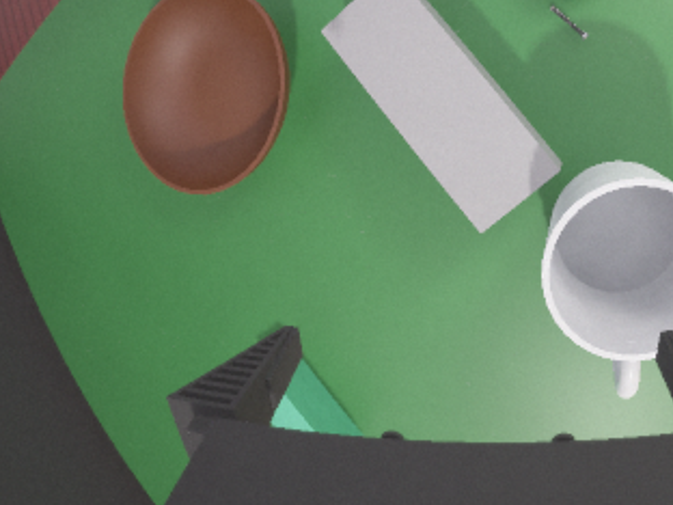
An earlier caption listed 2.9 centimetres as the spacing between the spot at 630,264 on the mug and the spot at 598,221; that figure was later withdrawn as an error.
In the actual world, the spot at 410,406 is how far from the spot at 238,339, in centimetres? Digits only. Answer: 13.5
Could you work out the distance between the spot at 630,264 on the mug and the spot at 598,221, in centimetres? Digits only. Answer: 3.2
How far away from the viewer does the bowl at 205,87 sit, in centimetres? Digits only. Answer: 36.9
